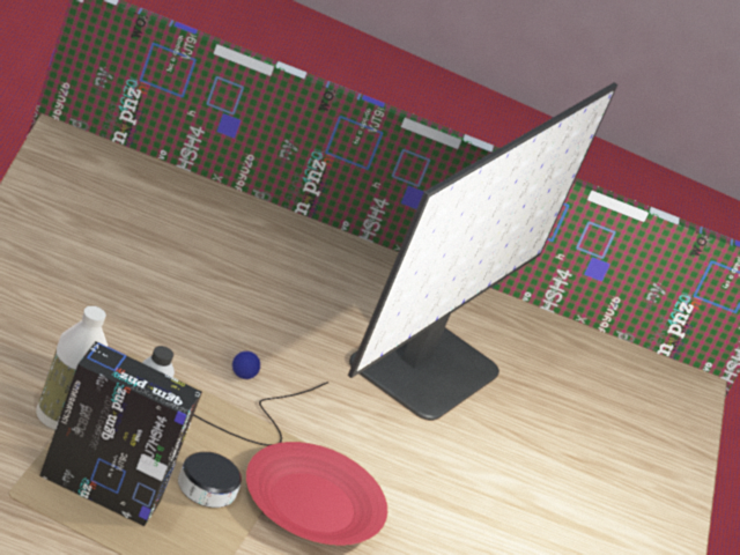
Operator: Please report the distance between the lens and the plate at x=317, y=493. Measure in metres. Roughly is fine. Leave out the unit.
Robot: 3.8
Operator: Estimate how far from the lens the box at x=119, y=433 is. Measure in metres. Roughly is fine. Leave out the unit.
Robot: 3.6
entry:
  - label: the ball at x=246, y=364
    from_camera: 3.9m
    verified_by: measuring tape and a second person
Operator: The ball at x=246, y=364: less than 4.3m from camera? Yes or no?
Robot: yes
